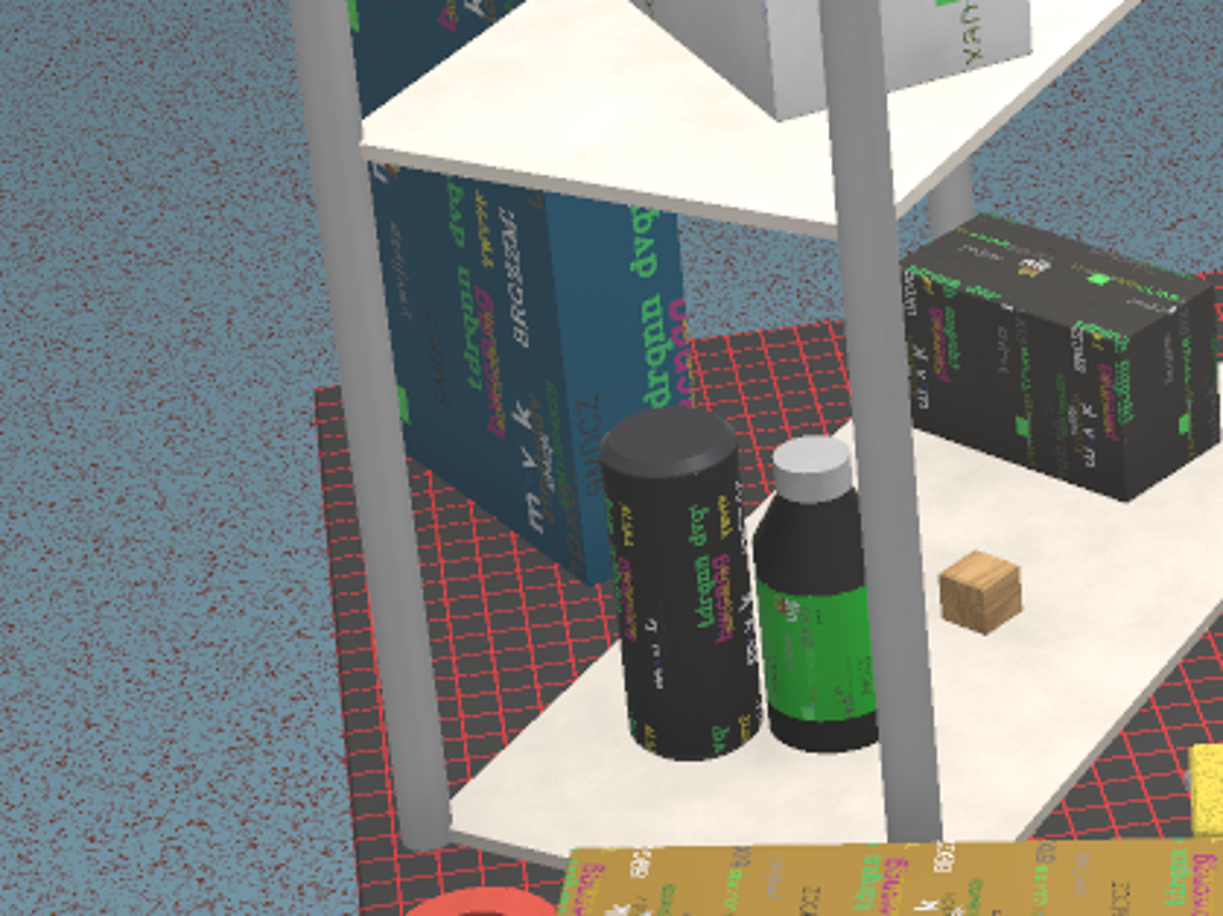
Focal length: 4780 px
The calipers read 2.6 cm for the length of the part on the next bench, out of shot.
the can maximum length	14 cm
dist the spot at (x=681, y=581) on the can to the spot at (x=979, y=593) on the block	15 cm
